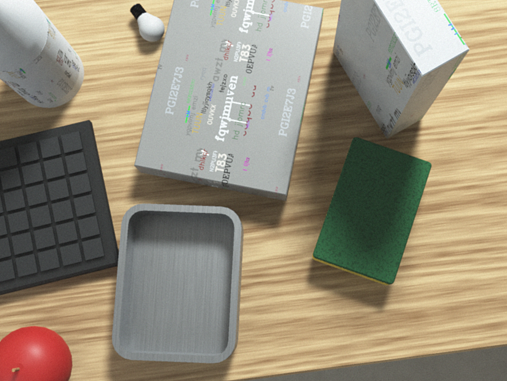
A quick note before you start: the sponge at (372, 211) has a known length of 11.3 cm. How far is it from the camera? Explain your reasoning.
Actual size = 11.3 cm (given)
Edges: (351, 273), (394, 149)
Apparent size = sqrt((394 - 351)**2 + (273 - 149)**2) = 131 px
Focal length ~ 750 px
Depth = focal length * actual size / apparent size = 750 * 11.3 / 131 = 64.7 cm
